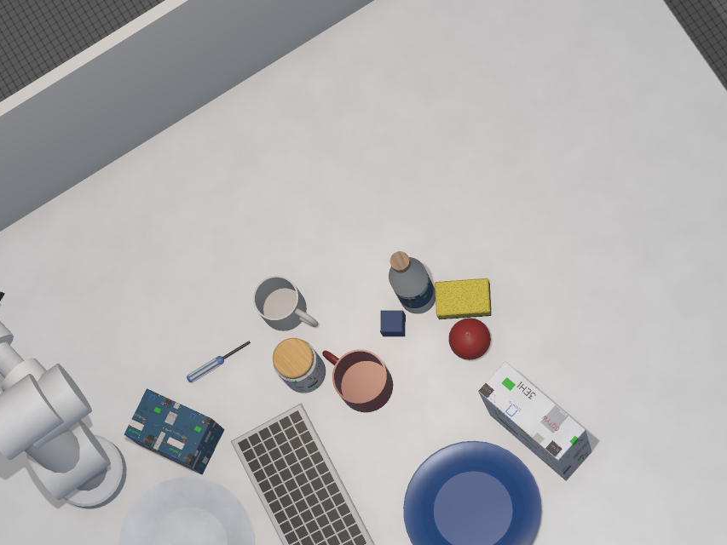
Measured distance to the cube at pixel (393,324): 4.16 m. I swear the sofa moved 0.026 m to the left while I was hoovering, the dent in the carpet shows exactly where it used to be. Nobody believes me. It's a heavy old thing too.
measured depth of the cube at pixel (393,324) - 4.16 m
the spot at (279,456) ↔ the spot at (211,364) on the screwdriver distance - 0.22 m
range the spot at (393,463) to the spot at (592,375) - 0.4 m
